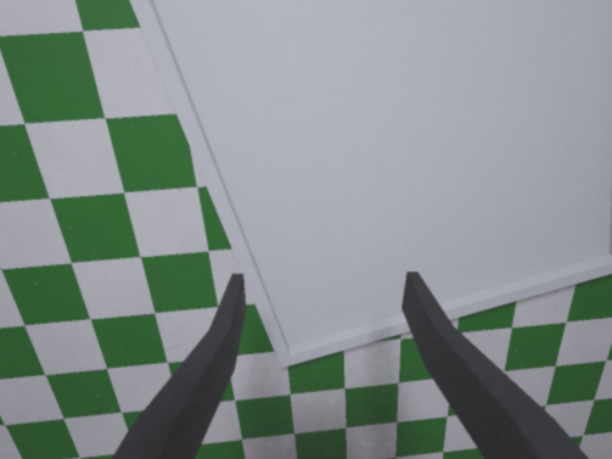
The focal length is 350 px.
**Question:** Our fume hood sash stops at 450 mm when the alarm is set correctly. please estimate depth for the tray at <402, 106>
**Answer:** Maybe 181 mm.

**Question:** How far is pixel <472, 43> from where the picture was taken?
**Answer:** About 171 mm from the camera.

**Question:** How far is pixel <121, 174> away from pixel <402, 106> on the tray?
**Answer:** Somewhere around 153 mm.

